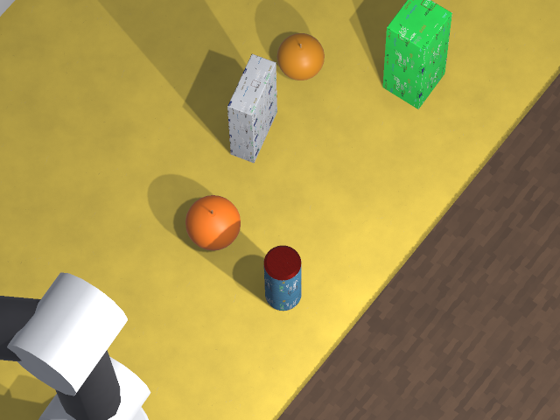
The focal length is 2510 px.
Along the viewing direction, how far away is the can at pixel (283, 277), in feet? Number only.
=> 11.6
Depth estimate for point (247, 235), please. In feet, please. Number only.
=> 12.1
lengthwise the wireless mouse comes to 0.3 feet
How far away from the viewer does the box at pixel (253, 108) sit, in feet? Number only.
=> 11.8
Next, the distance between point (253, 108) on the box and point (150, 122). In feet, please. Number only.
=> 0.8
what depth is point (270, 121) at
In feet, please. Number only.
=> 12.3
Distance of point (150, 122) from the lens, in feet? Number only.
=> 12.4
